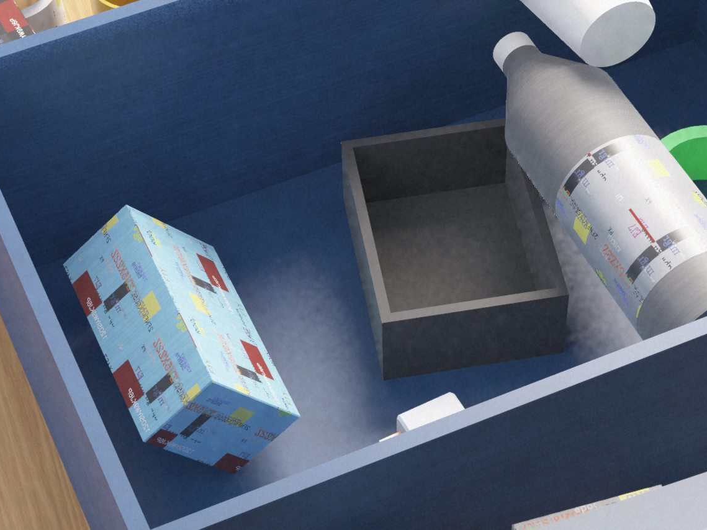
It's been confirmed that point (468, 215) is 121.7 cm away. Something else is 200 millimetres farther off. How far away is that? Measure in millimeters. 1417 millimetres.
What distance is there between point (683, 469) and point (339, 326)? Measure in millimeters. Approx. 230 millimetres.
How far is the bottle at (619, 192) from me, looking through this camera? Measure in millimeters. Approx. 1070 millimetres.
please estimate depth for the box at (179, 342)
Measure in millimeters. Approx. 1060 millimetres.
